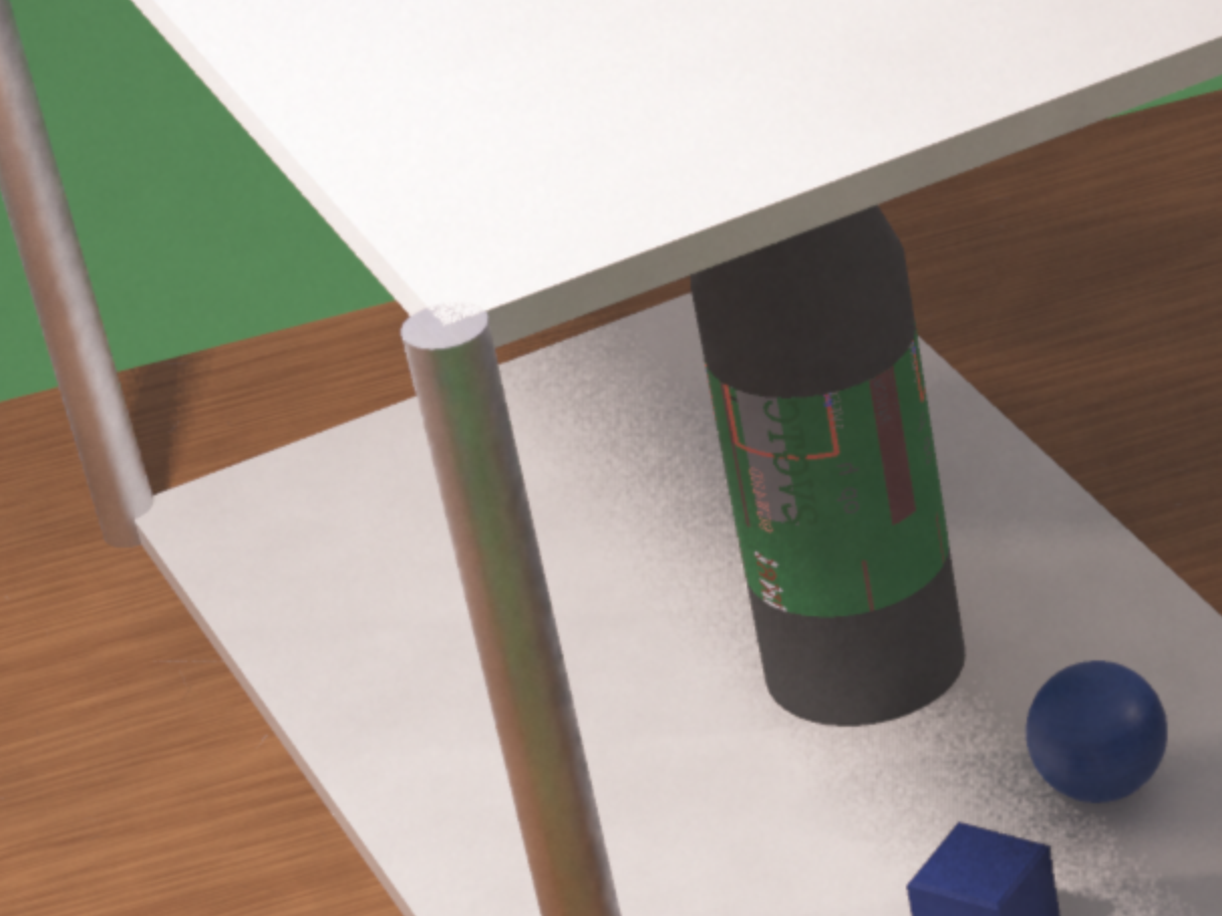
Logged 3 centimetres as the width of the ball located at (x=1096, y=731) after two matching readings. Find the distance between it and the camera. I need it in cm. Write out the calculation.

Real span ≈ 3.0 cm (given)
Opposite edges: (1025, 731), (1166, 731)
Span in the image = 1166 - 1025 = 141 px
Focal length ≈ 4200 px
Depth = focal length · real span / span in the image = 4200 · 3.0 / 141 = 89.4 cm
